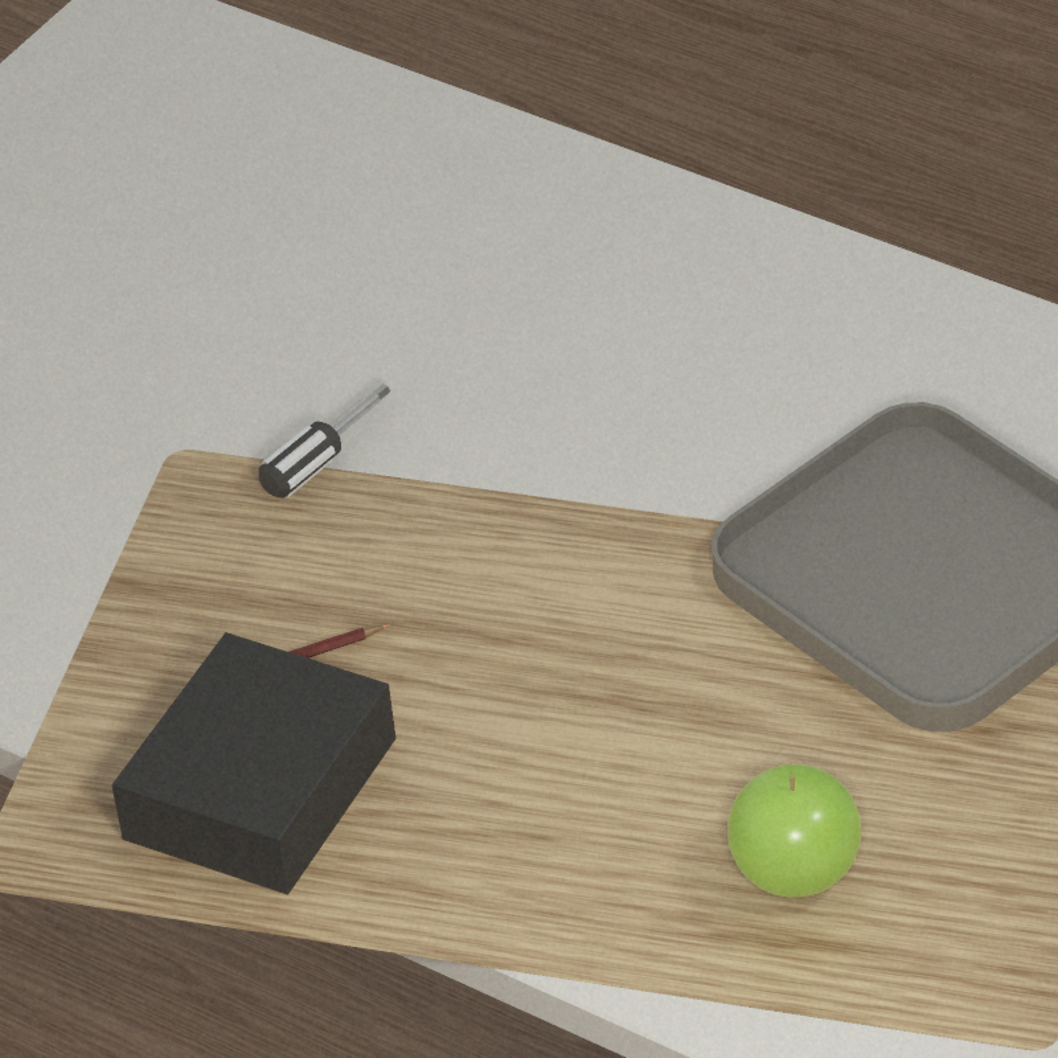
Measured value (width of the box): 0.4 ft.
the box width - 0.4 ft.
